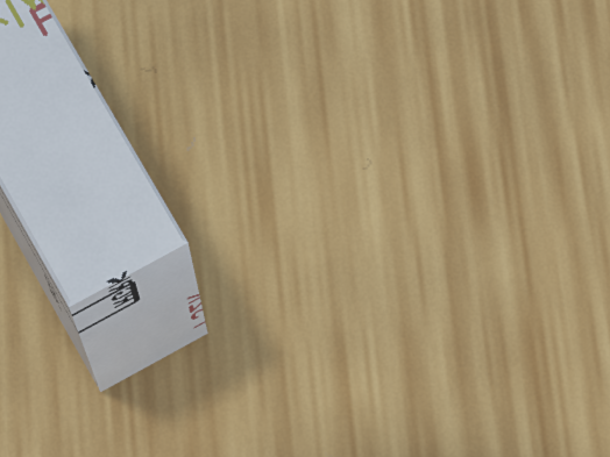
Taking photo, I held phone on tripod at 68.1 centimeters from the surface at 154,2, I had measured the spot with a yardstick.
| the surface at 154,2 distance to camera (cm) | 68.1 |
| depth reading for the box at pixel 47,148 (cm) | 59.5 |
